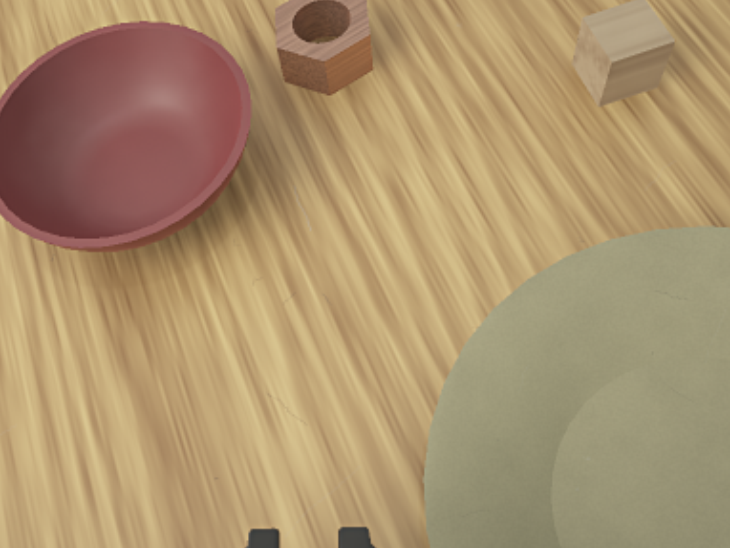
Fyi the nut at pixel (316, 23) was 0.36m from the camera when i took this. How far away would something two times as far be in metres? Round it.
0.72
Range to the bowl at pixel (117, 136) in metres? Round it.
0.34
